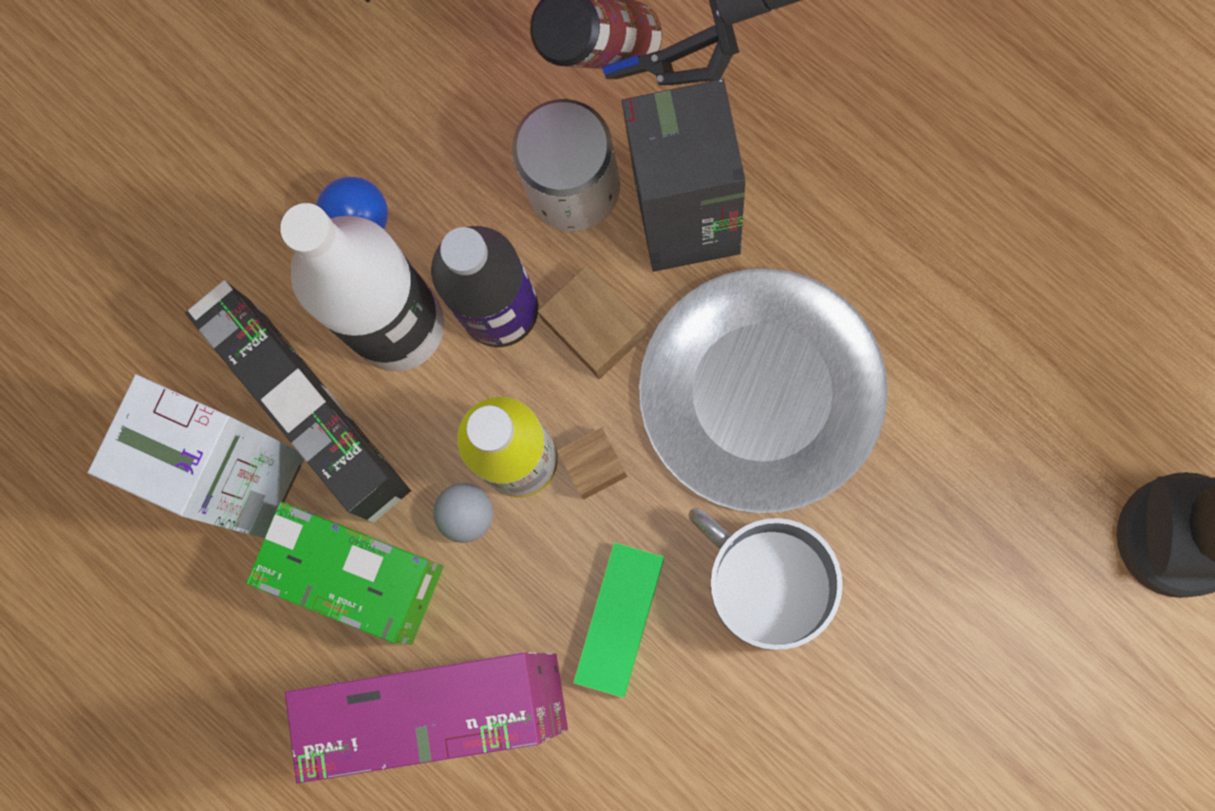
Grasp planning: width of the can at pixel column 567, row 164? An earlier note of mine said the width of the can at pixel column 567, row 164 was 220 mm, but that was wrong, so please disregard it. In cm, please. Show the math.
Depth ~ 121.9 cm
Opposite edges: (521, 180), (614, 149)
Size in pixels = sqrt((614 - 521)**2 + (180 - 149)**2) = 98 px
Focal length ~ 1670 px
True size = depth * size in pixels / focal length = 121.9 * 98 / 1670 = 7.2 cm
